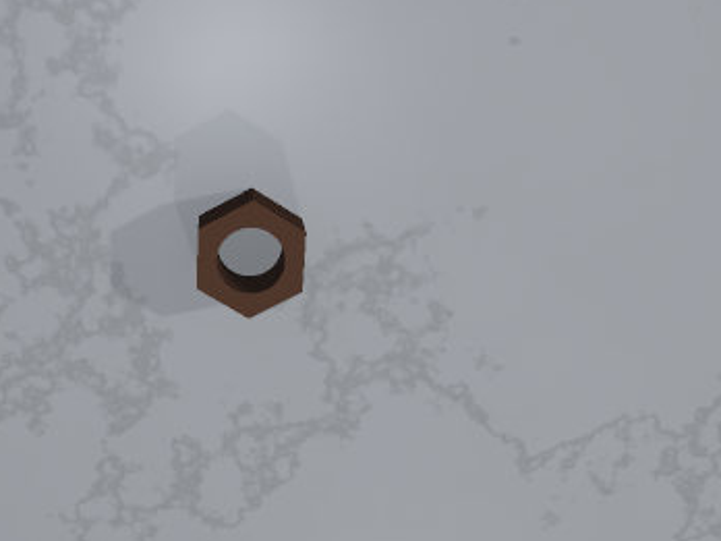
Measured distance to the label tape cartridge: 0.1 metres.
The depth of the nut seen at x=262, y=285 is 0.27 metres.
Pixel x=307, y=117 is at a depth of 0.27 metres.
